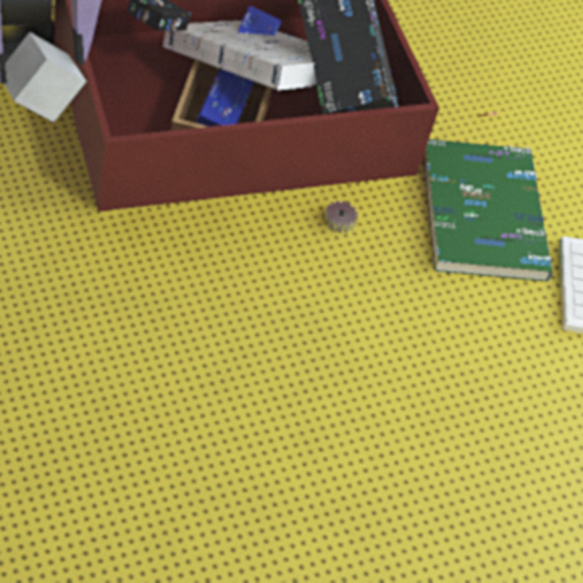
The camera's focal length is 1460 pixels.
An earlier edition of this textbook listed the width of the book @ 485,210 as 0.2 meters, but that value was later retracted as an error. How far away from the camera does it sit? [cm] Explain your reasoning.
Physical size ≈ 13.8 cm
Opposite edges: (430, 216), (539, 205)
Size in the image = √((539 − 430)² + (216 − 205)²) = 110 px
Distance from the camera = focal length × physical size / size in the image = 1460 × 13.8 / 110 = 183.2 cm
